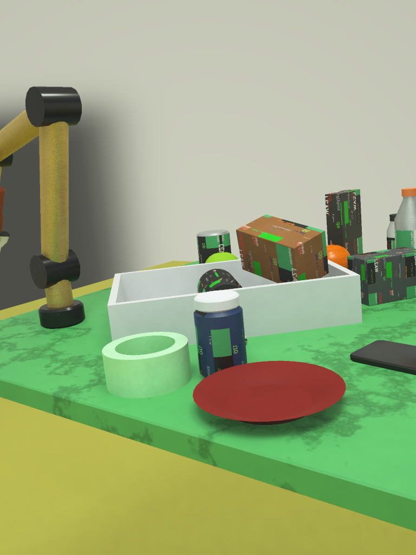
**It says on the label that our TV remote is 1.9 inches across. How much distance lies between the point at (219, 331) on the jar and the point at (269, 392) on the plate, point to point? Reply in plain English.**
The straight-line distance between the point at (219, 331) on the jar and the point at (269, 392) on the plate is 3.7 inches.

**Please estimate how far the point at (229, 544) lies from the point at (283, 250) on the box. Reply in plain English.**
Measured point to point, the point at (283, 250) on the box and the point at (229, 544) are 51.1 inches apart.

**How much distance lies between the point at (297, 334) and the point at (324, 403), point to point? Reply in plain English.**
Straight-line distance, the point at (297, 334) to the point at (324, 403): 10.9 inches.

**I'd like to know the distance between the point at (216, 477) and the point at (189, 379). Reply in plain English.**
From the point at (216, 477) to the point at (189, 379) it is 64.9 inches.

